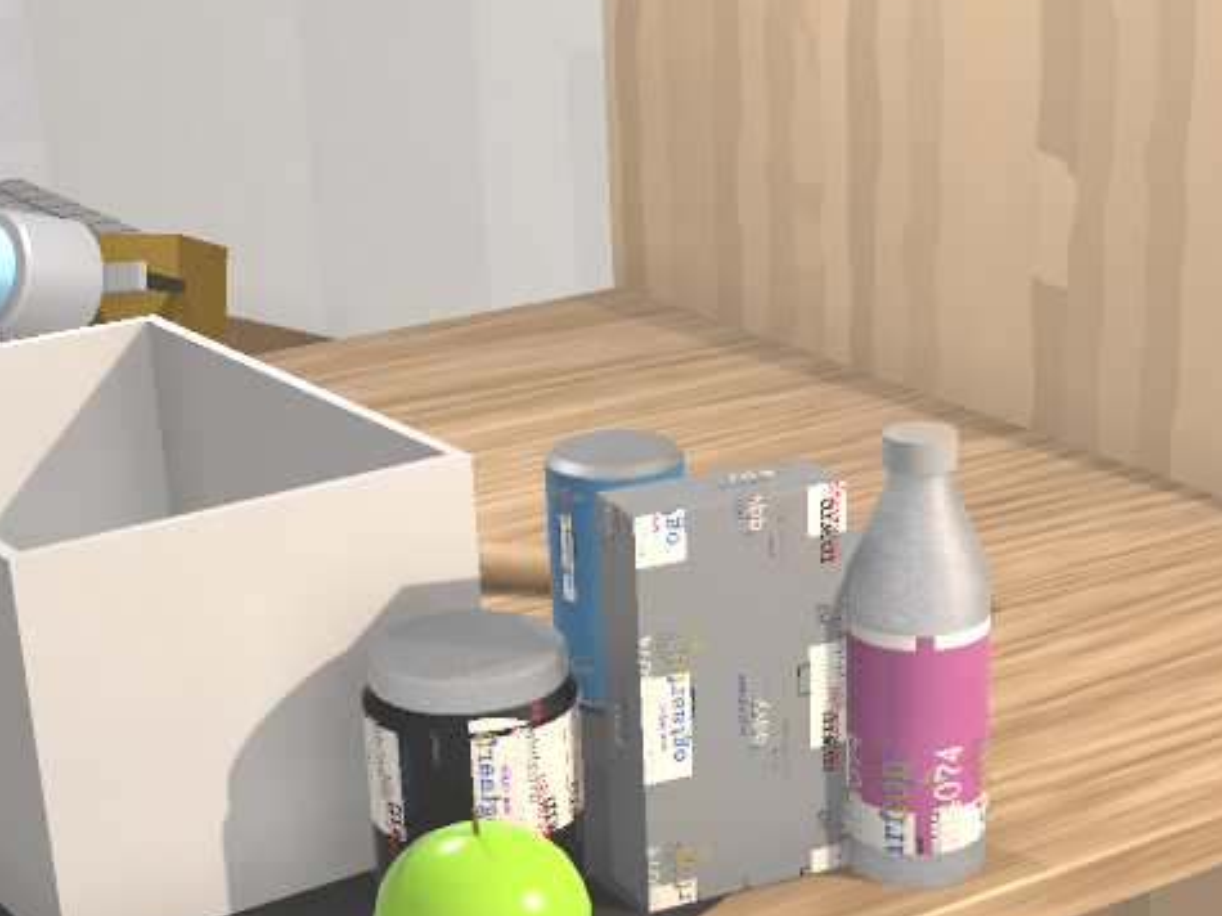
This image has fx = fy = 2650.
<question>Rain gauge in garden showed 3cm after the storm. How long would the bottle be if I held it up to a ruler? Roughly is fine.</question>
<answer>19cm</answer>
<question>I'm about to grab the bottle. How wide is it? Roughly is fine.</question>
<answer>6cm</answer>
